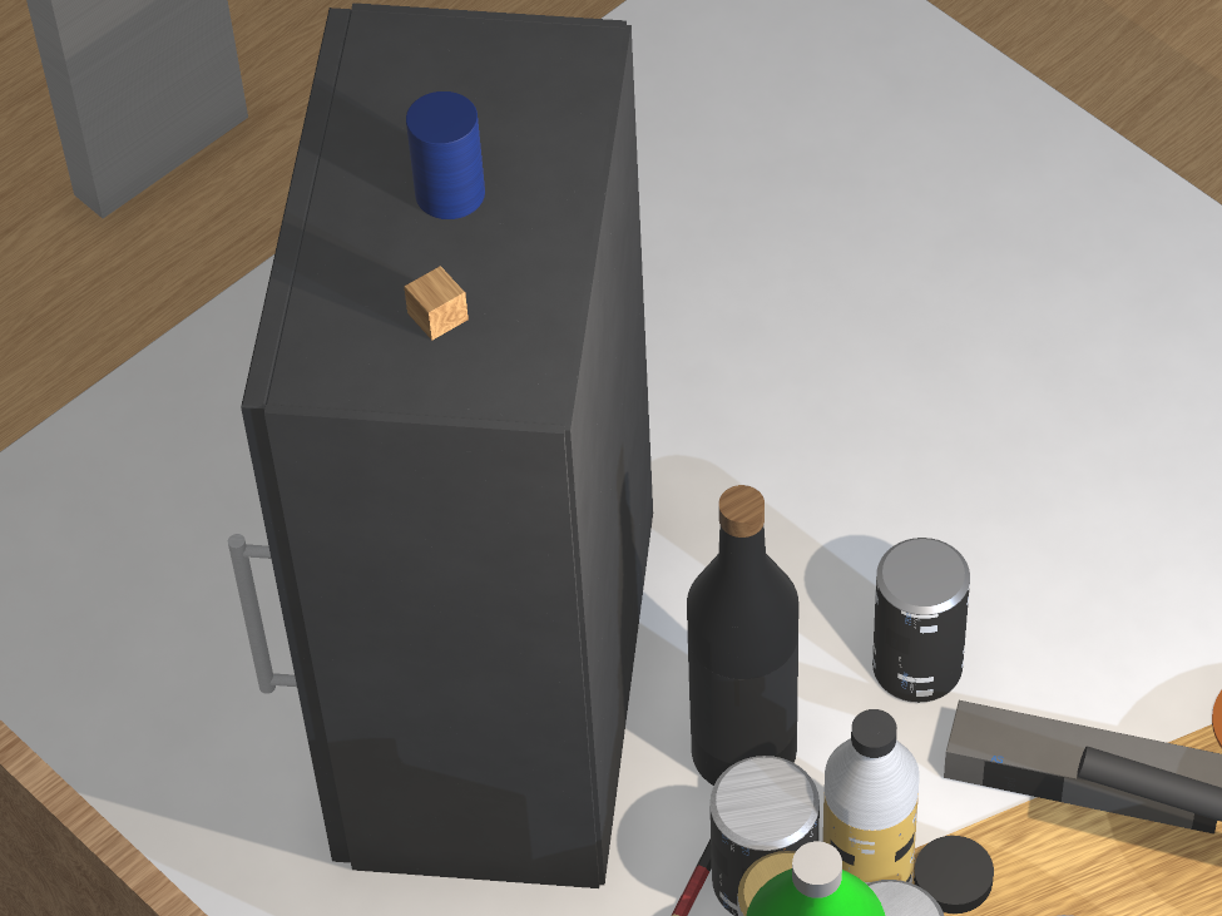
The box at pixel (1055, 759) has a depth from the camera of 246 centimetres.
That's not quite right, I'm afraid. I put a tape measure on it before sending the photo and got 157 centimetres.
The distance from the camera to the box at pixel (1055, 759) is 157 centimetres.
